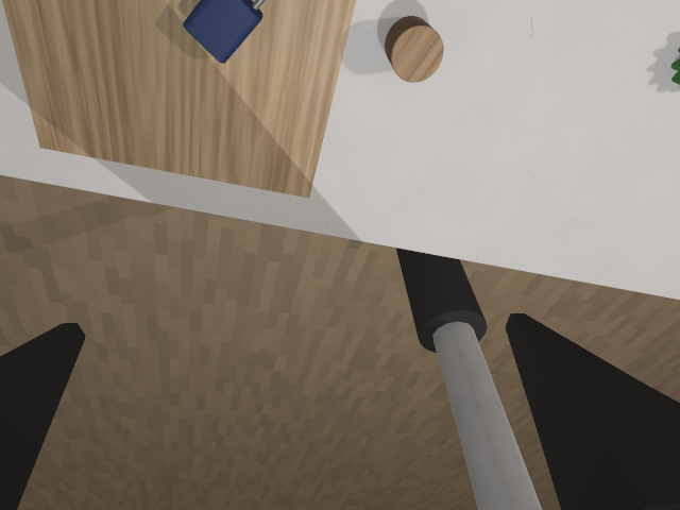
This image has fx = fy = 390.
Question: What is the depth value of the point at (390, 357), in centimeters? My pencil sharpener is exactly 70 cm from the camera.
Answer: 205 cm

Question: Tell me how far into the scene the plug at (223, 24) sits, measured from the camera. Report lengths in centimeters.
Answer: 26 cm

